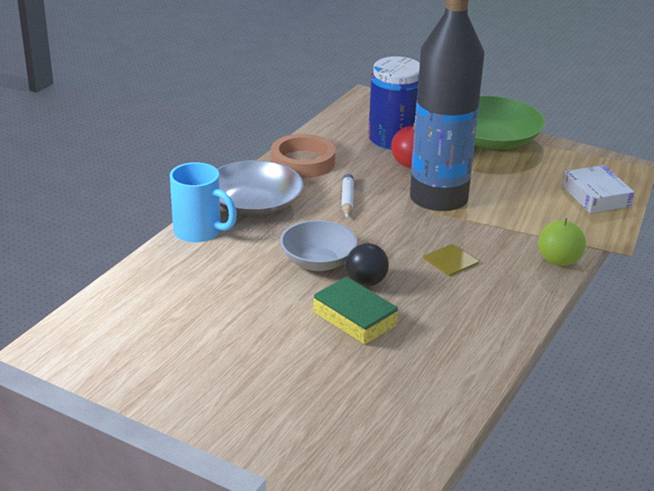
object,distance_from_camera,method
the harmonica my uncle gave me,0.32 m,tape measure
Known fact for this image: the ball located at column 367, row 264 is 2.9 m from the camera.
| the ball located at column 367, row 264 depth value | 2.9 m |
